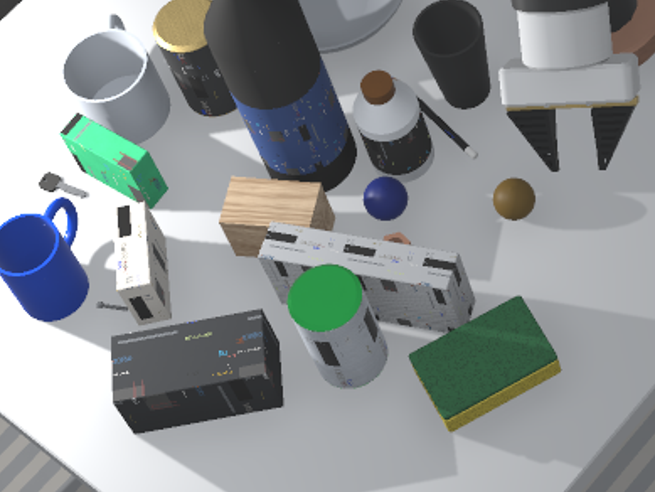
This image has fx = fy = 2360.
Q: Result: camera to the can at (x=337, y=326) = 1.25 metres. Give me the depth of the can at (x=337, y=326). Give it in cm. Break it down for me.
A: Distance from the camera ~ 125.0 cm (your figure)
So the depth is 125.0 cm.
